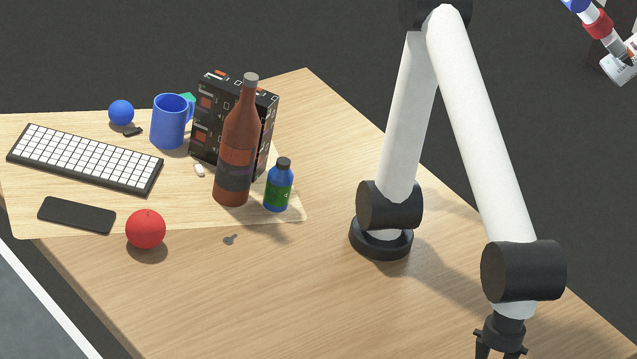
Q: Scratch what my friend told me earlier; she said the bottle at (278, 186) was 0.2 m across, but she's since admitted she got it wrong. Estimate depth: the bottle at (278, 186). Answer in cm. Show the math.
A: Real size ≈ 5.2 cm
Opposite edges: (266, 181), (291, 186)
Size in the image = √((291 − 266)² + (186 − 181)²) = 25 px
Focal length ≈ 1450 px
Distance from the camera = focal length × real size ÷ size in the image = 1450 × 5.2 ÷ 25 = 301.6 cm
